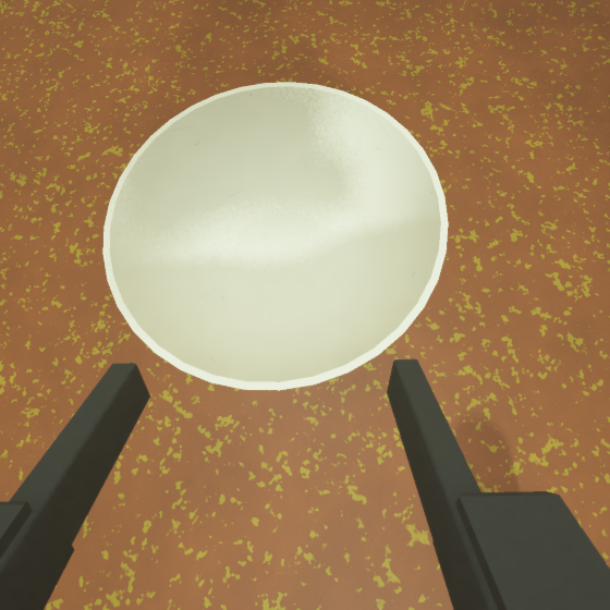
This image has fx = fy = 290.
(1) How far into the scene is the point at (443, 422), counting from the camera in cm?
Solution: Roughly 6.4 centimeters.
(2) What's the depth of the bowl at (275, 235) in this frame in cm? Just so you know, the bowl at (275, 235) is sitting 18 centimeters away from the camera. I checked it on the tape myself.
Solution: No need to estimate: it's 18 centimeters.
